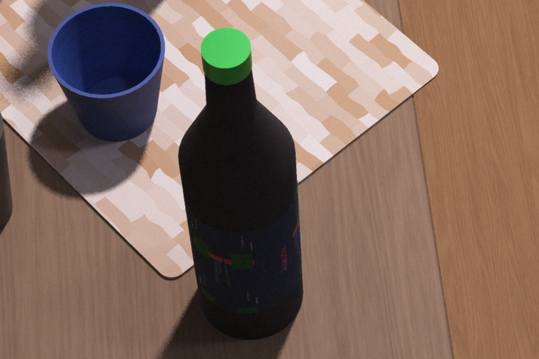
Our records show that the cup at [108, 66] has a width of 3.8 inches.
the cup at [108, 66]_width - 3.8 inches
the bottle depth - 54.3 inches
